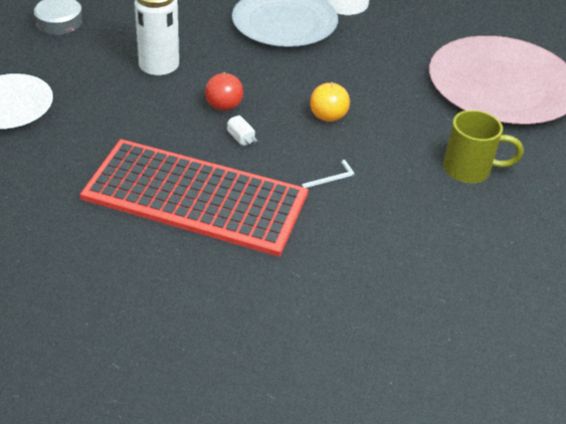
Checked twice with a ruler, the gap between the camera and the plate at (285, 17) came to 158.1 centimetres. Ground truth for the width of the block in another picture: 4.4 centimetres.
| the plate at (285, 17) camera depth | 158.1 centimetres |
